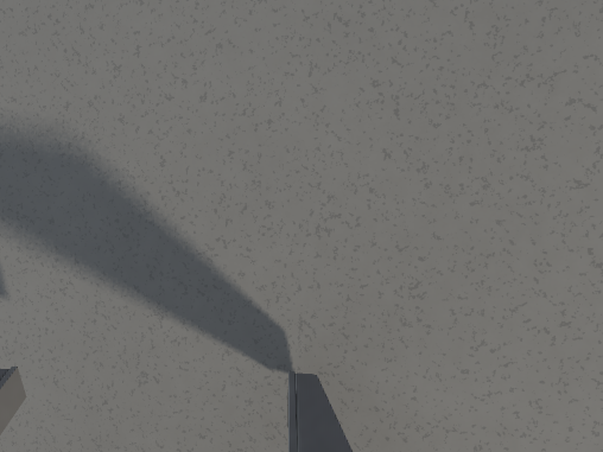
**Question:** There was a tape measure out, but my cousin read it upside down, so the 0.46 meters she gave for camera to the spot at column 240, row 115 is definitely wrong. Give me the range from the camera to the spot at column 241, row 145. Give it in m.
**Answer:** about 0.108 meters

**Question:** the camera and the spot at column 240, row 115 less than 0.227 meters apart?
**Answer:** yes

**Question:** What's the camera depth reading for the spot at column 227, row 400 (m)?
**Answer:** about 0.116 meters

